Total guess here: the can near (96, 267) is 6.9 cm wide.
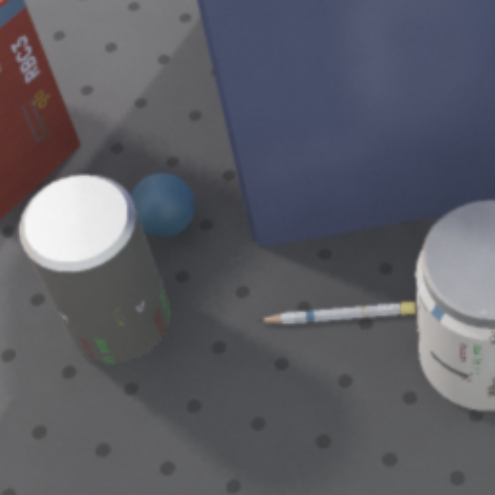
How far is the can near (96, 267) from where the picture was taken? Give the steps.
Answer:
Actual size ≈ 6.2 cm
Edges: (49, 293), (146, 244)
Apparent size = √((146 − 49)² + (293 − 244)²) = 109 px
Focal length ≈ 1300 px
Distance from the camera = focal length × actual size / apparent size = 1300 × 6.2 / 109 = 73.9 cm
